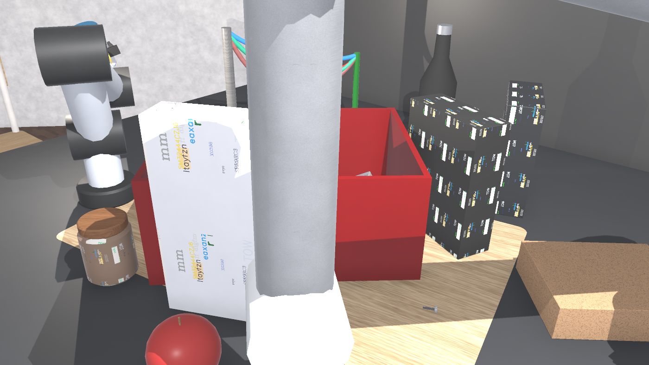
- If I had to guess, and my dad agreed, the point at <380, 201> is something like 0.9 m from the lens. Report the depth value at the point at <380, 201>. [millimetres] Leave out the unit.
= 696
